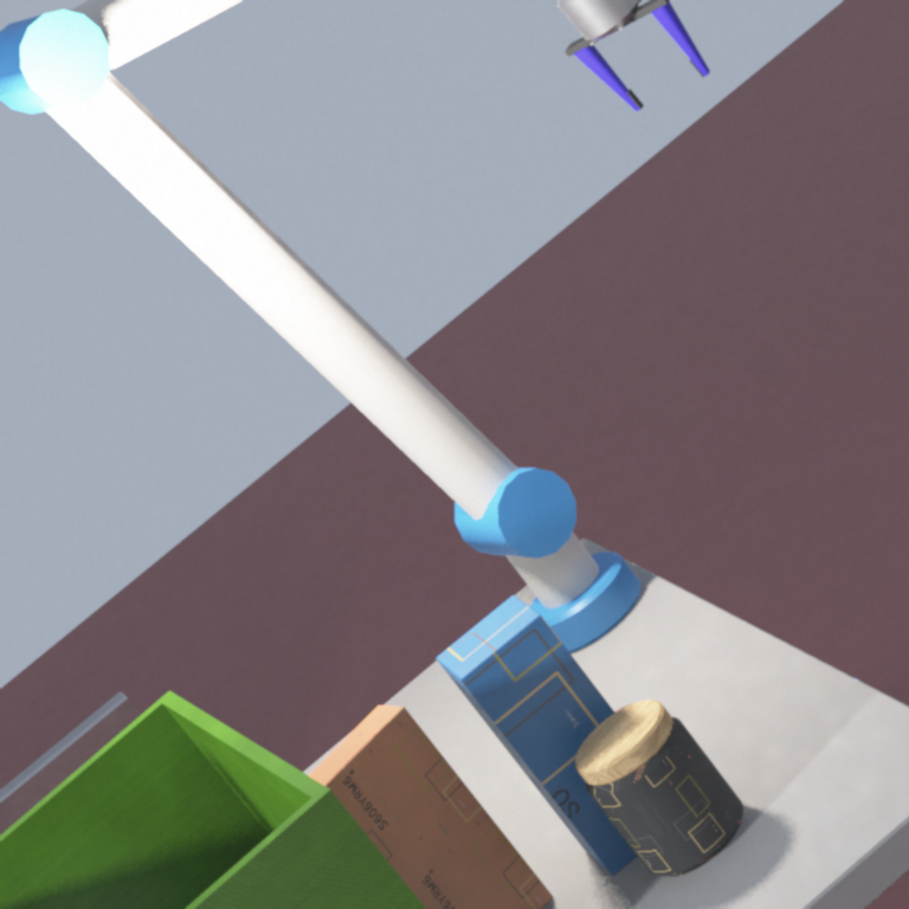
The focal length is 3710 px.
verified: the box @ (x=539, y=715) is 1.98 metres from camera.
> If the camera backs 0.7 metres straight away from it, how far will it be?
It works out to 2.68 metres.
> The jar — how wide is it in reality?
0.06 metres wide.
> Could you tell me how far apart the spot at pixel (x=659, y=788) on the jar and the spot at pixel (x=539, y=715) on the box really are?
Straight line: 0.09 metres.
